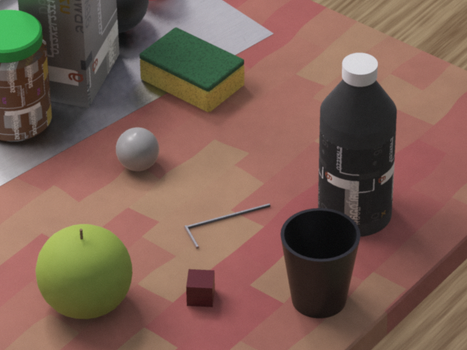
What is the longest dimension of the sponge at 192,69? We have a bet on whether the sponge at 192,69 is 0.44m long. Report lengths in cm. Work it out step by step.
Distance ≈ 212.0 cm
Edges: (148, 47), (236, 91)
Apparent span = sqrt((236 - 148)^2 + (91 - 47)^2) = 98 px
Focal length ≈ 2220 px
Real span = distance * apparent span / focal length = 212.0 * 98 / 2220 = 9.4 cm
